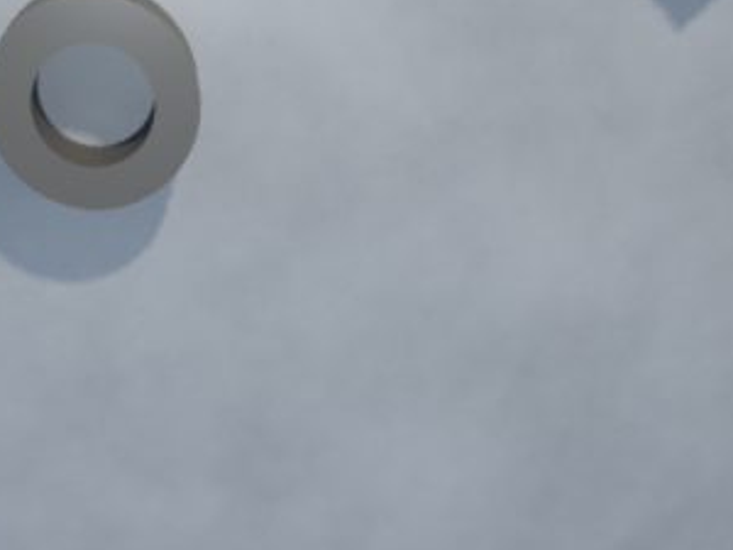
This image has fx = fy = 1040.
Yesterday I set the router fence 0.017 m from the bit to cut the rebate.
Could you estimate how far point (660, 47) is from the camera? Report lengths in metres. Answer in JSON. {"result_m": 0.31}
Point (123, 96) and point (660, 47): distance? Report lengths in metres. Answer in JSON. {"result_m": 0.148}
